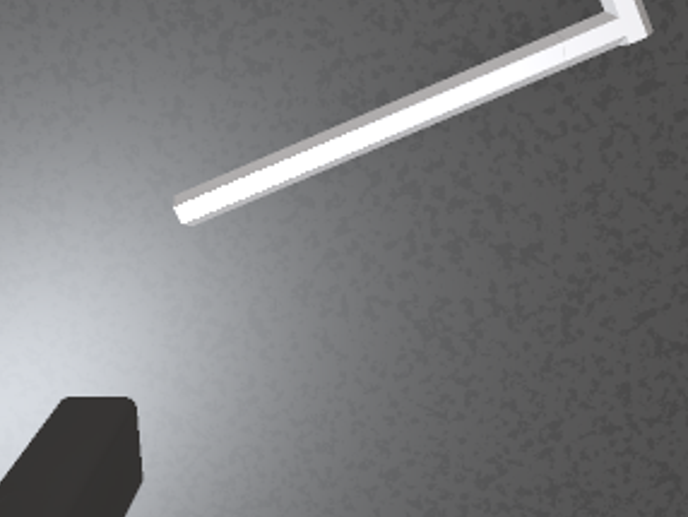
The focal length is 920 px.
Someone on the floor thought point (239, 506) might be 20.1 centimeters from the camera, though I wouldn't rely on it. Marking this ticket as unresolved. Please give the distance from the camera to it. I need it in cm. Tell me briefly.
18.4 centimeters.
